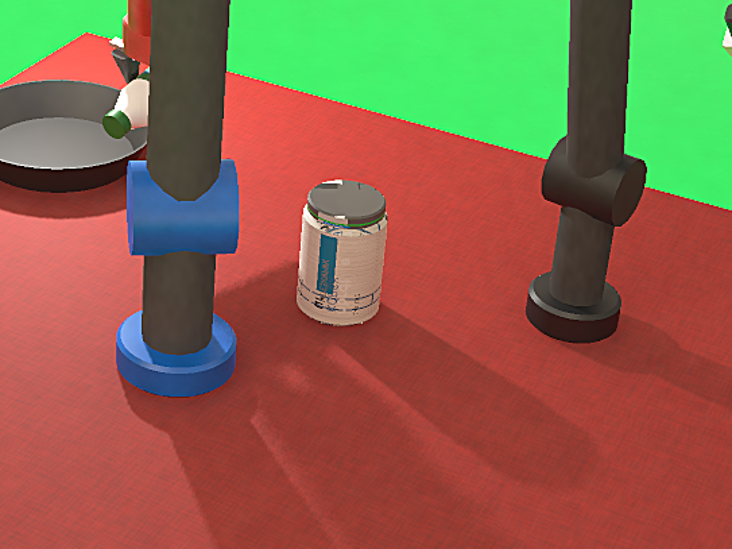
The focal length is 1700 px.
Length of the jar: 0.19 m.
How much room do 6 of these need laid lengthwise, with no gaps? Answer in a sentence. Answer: That would be 1.14 m.
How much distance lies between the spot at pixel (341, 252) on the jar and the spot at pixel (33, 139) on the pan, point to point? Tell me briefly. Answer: 0.67 m
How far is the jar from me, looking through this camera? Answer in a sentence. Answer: That's 2.18 m.
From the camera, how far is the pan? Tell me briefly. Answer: Depth: 2.68 m.
